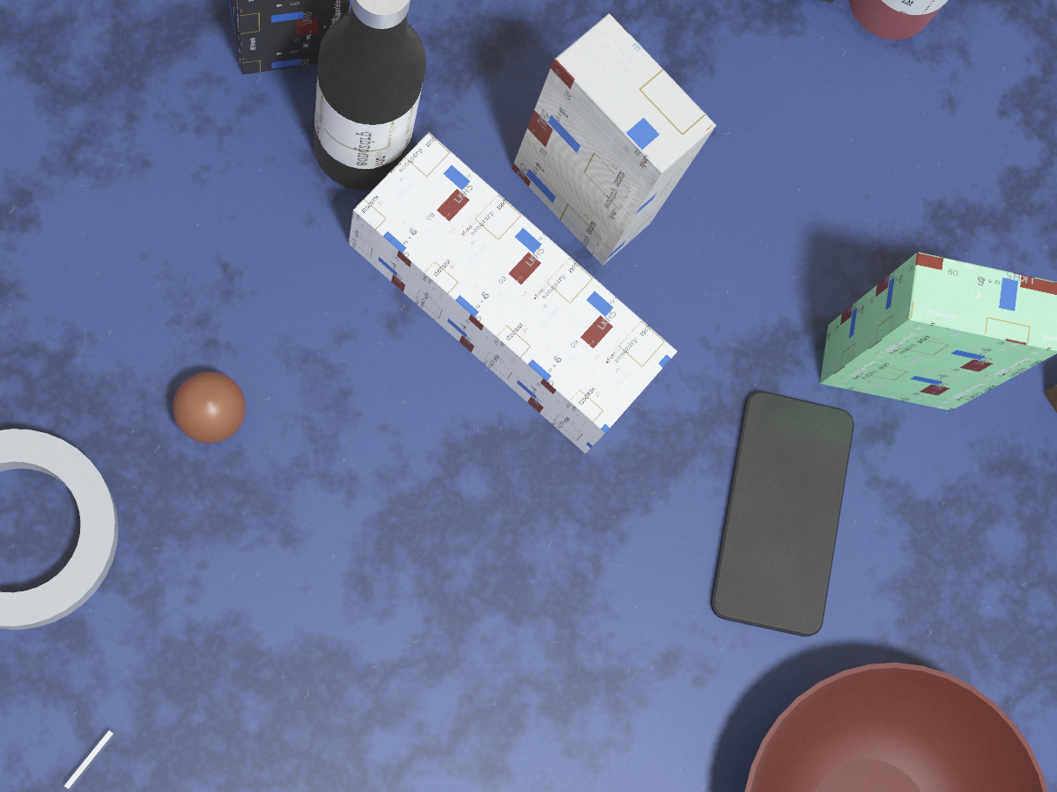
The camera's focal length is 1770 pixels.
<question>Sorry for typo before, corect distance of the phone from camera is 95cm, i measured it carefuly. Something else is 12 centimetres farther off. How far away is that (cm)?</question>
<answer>It works out to 107 centimetres.</answer>
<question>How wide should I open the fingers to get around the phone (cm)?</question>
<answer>6.1 centimetres wide.</answer>
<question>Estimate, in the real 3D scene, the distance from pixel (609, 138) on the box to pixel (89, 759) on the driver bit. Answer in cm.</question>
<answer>I get 39.8 centimetres.</answer>
